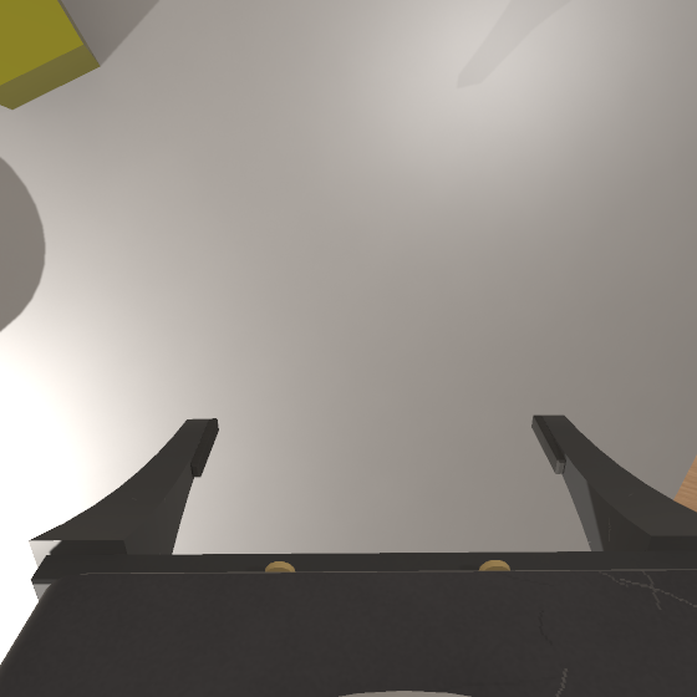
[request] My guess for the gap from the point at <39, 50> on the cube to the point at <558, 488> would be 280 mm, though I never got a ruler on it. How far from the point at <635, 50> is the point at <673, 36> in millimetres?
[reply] 21 mm
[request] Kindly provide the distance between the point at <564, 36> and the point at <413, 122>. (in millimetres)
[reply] 77 mm
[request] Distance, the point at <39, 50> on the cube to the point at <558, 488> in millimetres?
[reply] 302 mm
